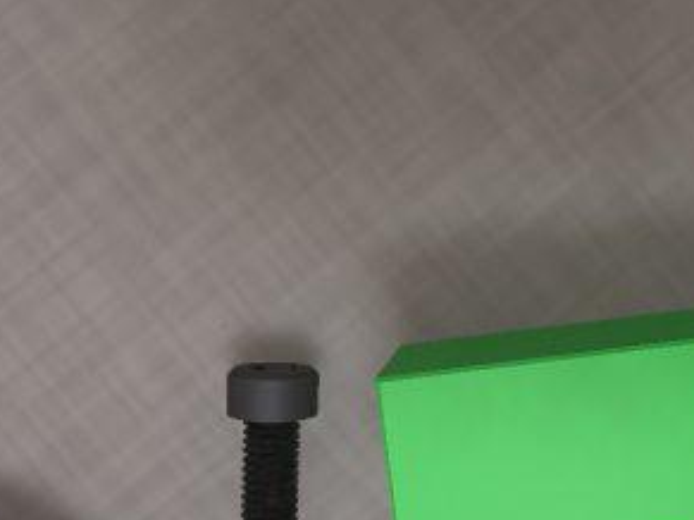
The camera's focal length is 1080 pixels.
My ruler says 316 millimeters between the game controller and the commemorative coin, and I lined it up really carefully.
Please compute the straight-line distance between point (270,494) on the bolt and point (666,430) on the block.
About 114 millimeters

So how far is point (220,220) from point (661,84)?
About 132 millimeters

